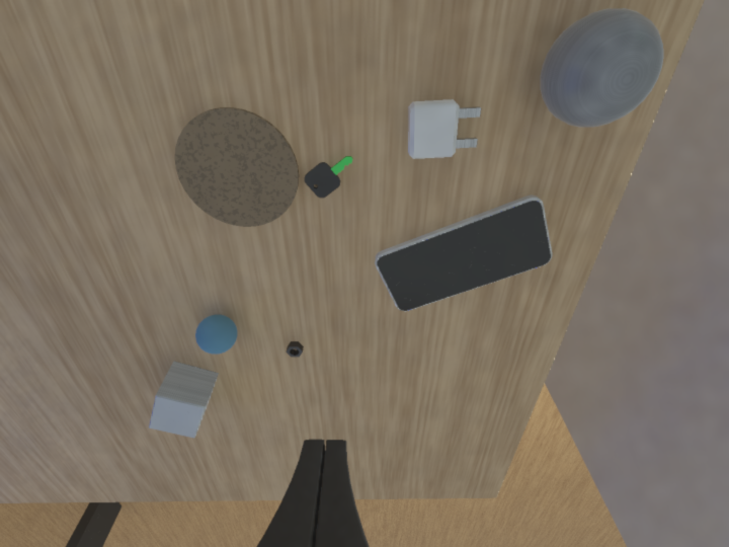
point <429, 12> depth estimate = 25 cm.
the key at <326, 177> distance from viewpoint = 31 cm.
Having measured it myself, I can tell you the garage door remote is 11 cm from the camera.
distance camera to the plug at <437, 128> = 28 cm.
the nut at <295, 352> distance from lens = 43 cm.
